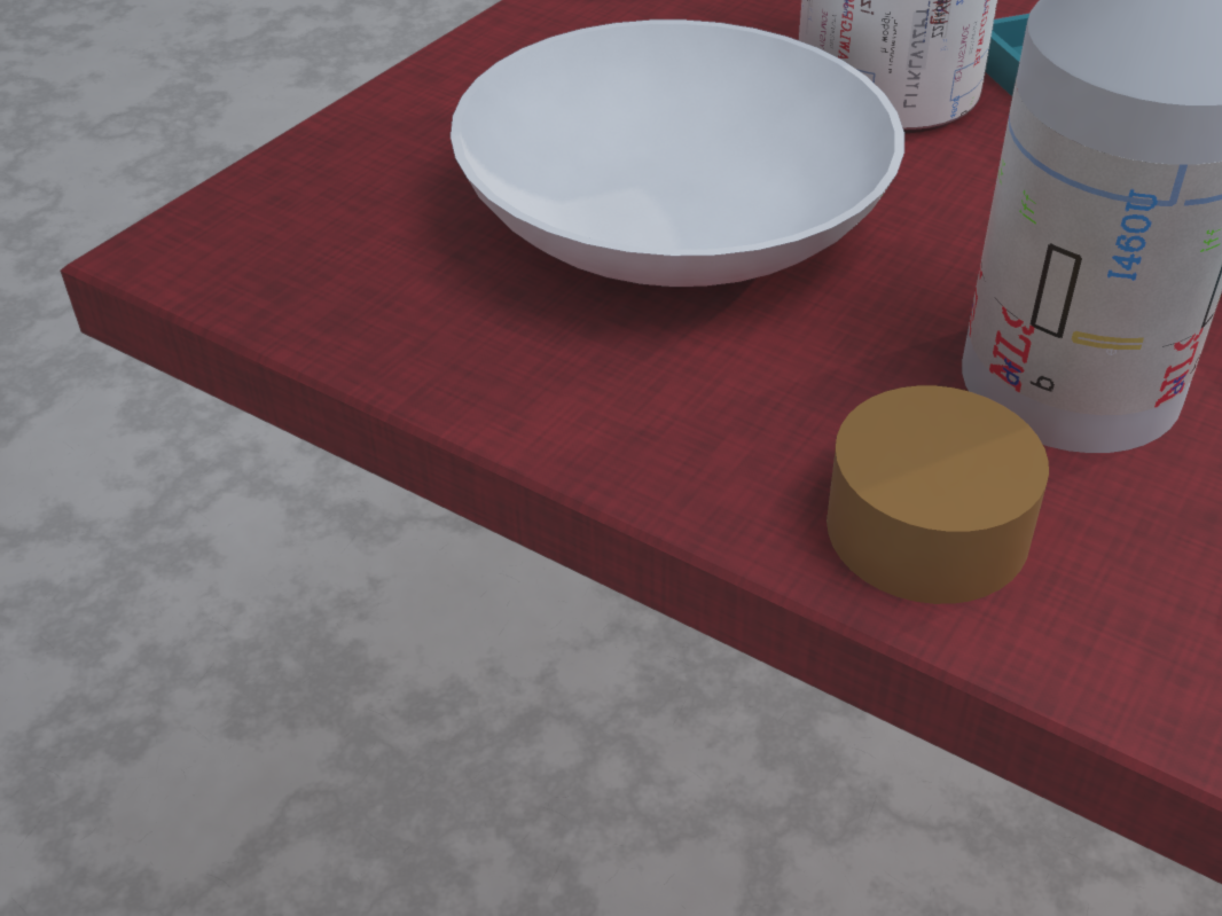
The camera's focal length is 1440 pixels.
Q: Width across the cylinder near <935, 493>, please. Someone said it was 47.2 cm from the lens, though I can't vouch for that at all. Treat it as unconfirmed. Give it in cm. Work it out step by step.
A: Distance: about 37.3 cm
Edge pixels: (833, 469), (1037, 520)
Apparent size = sqrt((1037 - 833)^2 + (520 - 469)^2) = 210 px
Actual size = distance * apparent size / focal length = 37.3 * 210 / 1440 = 5.4 cm
